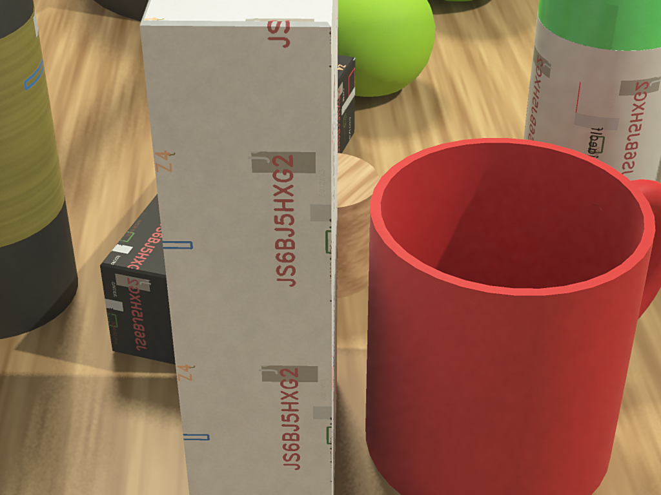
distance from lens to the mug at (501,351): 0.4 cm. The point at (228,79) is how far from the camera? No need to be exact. 24 cm
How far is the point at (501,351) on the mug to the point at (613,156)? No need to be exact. 14 cm
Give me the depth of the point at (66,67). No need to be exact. 60 cm
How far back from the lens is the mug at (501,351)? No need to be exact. Roughly 31 cm. The 0.4 cm figure must have the wrong number or unit.
